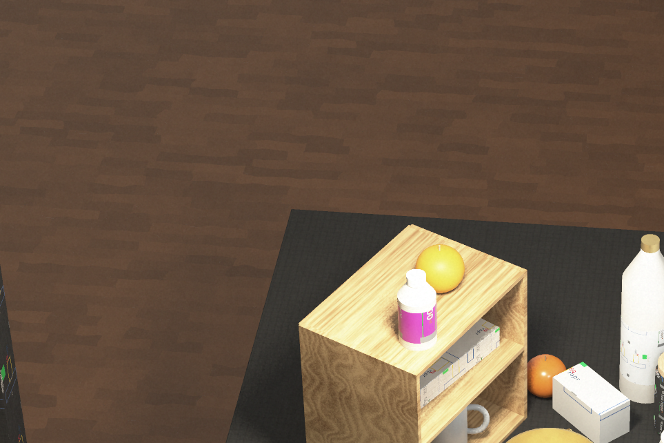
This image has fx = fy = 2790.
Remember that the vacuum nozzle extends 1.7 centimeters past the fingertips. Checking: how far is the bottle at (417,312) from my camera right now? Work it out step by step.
Real size: about 5.8 cm
Edge pixels: (398, 310), (436, 309)
Size in the image = sqrt((436 - 398)^2 + (310 - 309)^2) = 38 px
Depth = focal length * real size / size in the image = 2790 * 5.8 / 38 = 425.8 cm
